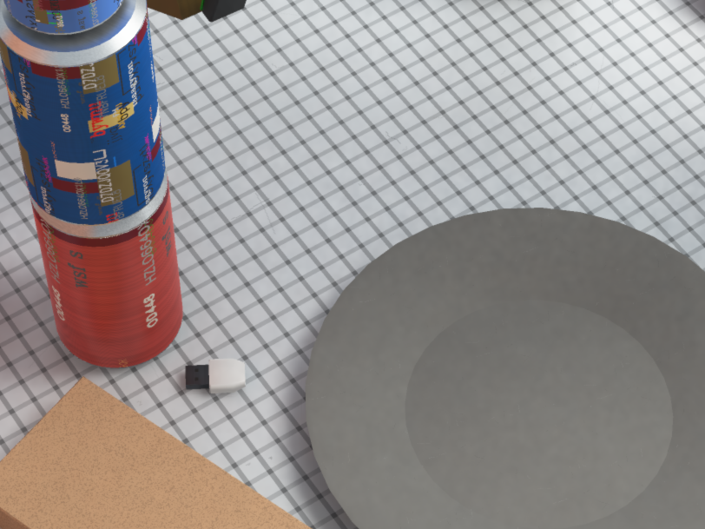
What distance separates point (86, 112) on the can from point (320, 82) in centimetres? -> That's roughly 30.1cm.
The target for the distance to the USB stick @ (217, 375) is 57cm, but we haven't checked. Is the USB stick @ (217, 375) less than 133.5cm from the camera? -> Yes.
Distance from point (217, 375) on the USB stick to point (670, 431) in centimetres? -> Approximately 23.1cm.
